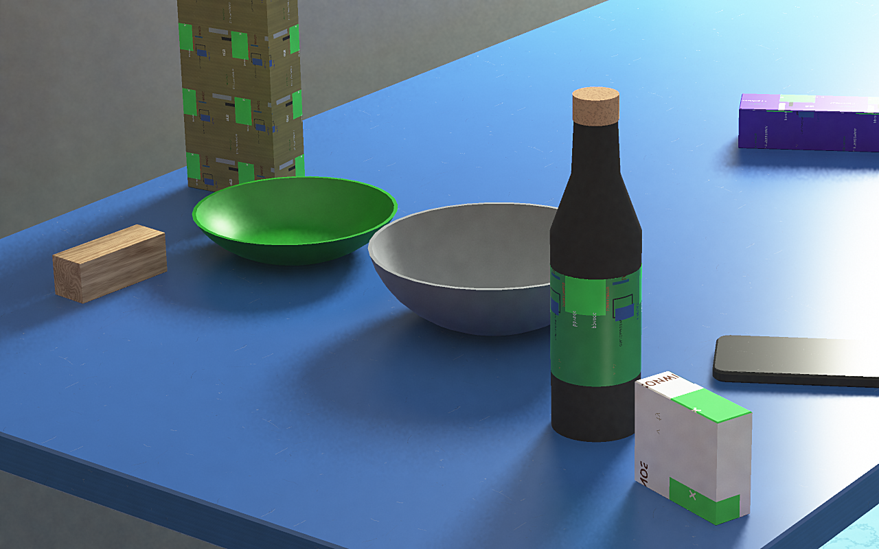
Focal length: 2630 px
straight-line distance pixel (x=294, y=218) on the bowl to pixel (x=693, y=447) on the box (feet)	2
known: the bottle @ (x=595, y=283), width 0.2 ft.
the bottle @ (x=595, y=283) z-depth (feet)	5.7
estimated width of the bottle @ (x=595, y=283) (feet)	0.2
